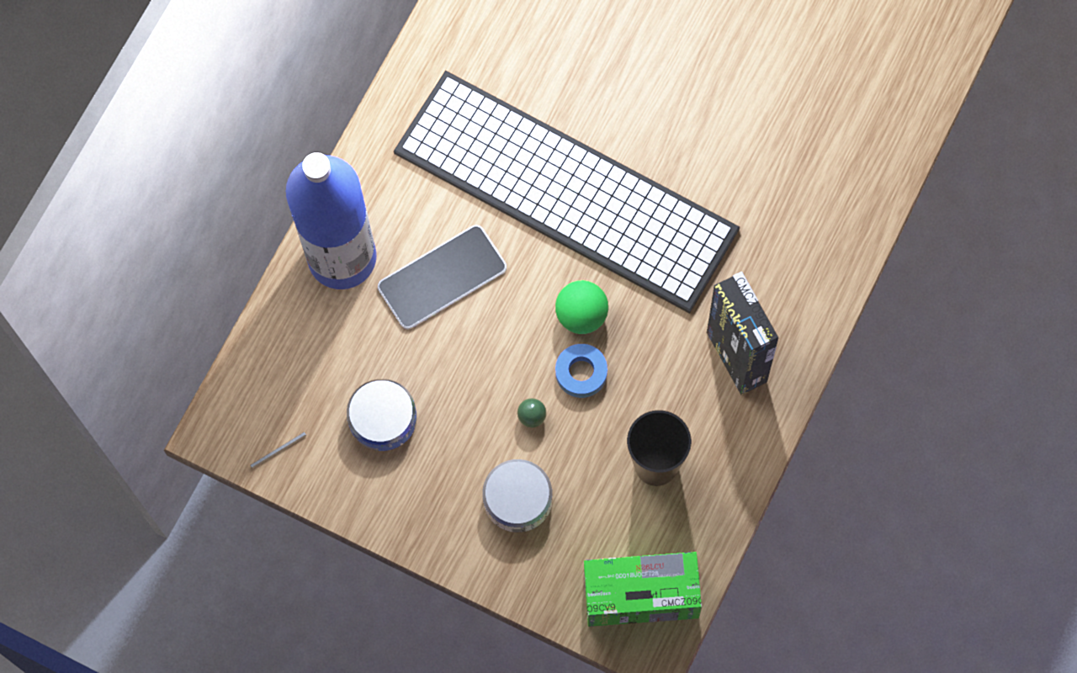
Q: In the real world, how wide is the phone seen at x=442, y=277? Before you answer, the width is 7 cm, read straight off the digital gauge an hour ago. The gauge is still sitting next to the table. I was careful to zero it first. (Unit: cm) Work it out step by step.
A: Real span = 7.0 cm (given)
So the width is 7.0 cm.
